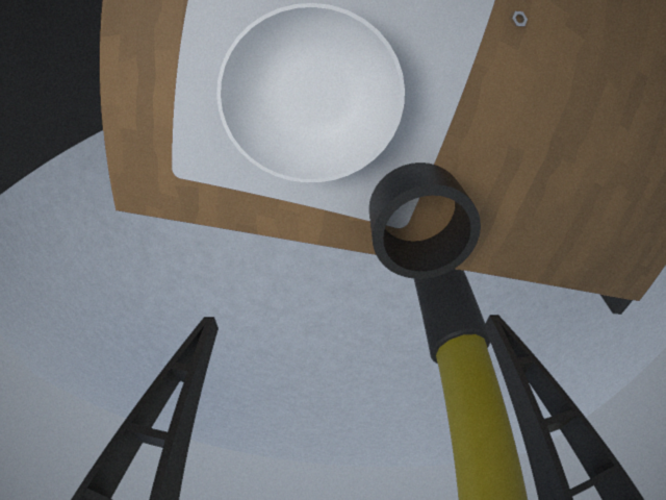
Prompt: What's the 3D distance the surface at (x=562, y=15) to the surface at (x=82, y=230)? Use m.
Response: 2.039 metres

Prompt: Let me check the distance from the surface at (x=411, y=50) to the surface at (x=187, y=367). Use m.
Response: 0.249 metres

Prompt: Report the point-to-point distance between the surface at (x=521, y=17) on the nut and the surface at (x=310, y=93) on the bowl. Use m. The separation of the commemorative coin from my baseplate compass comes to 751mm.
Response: 0.192 metres

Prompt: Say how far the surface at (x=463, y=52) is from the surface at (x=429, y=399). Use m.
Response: 2.575 metres

